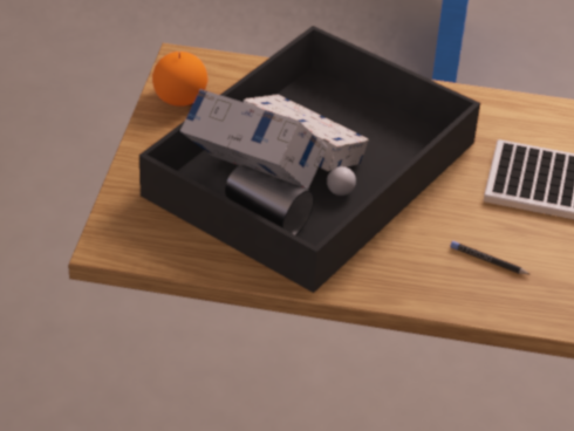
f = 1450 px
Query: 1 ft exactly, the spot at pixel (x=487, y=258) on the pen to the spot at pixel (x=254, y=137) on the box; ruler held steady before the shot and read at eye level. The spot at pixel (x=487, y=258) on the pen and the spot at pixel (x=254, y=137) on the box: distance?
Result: 1 ft
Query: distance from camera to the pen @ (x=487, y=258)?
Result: 5.5 ft
